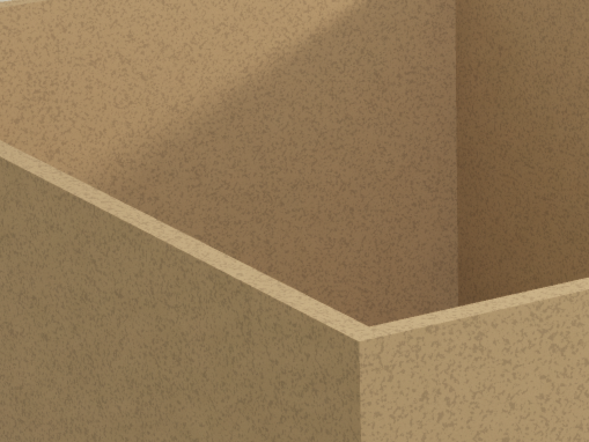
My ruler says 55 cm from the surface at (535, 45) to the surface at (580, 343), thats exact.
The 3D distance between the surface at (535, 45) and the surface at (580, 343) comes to 55 cm.
